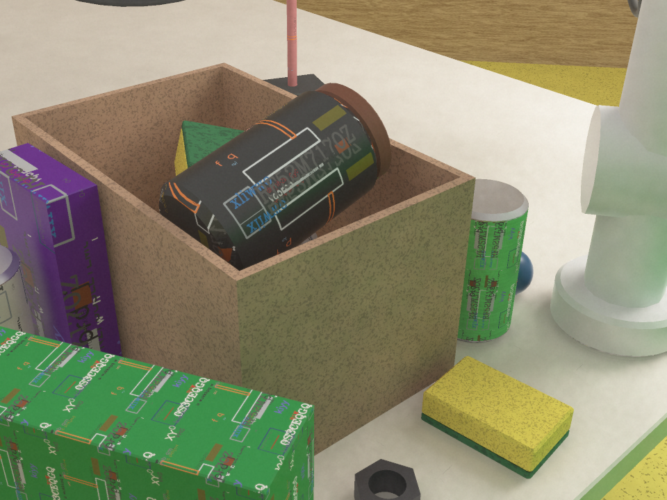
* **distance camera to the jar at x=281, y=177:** 0.53m
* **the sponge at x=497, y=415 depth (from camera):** 0.59m
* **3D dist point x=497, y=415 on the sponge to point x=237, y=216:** 0.23m
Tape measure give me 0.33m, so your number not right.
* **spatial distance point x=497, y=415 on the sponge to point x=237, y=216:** 0.33m
